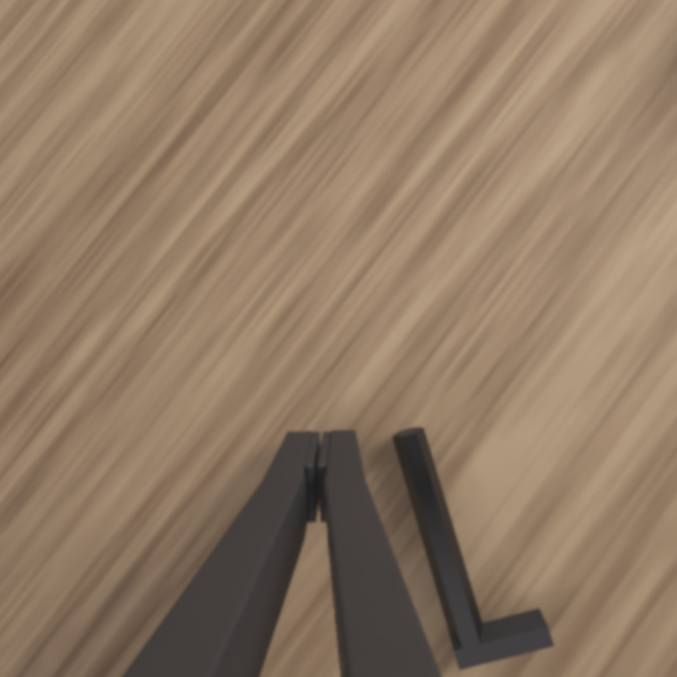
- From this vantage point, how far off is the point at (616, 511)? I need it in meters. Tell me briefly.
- About 0.11 metres.
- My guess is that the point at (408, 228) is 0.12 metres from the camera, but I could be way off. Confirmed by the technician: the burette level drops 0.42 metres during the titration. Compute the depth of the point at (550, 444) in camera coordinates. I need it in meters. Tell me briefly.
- 0.113 metres, roughly.
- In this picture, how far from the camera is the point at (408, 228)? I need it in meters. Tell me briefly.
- The point at (408, 228) sits about 0.121 metres away.
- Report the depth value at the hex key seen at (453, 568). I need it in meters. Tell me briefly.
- Depth: 0.107 metres.
